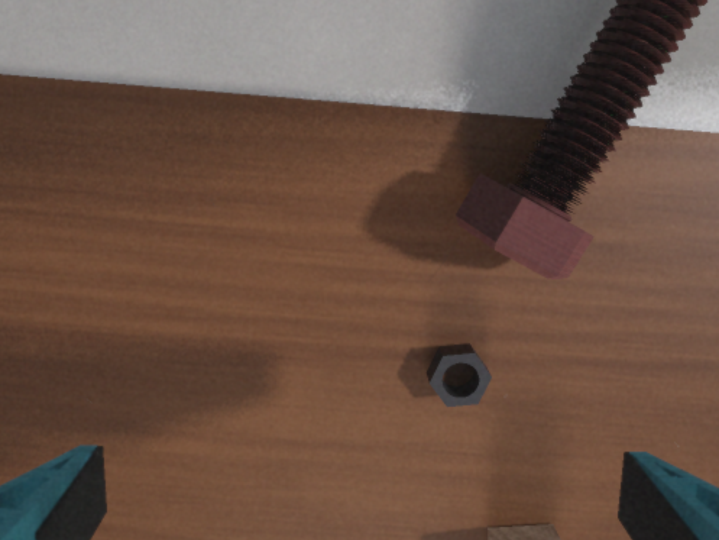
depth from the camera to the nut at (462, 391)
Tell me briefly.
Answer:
Depth: 8.2 in.
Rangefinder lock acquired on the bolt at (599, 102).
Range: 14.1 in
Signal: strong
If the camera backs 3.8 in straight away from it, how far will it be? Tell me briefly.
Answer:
It works out to 17.9 in.
